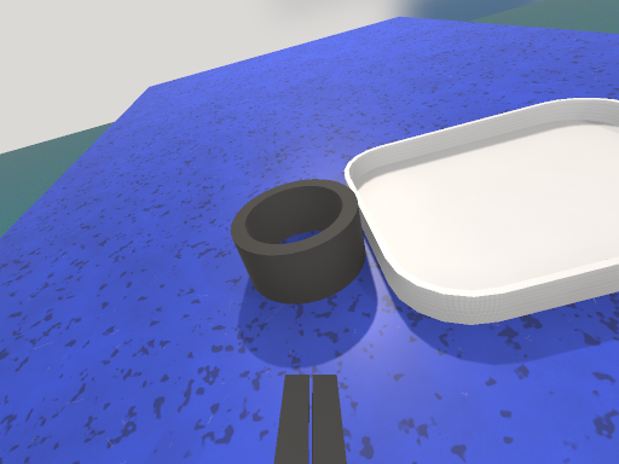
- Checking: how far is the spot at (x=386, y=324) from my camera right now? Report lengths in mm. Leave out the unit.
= 216
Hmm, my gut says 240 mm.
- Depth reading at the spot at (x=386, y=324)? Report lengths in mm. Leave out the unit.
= 216
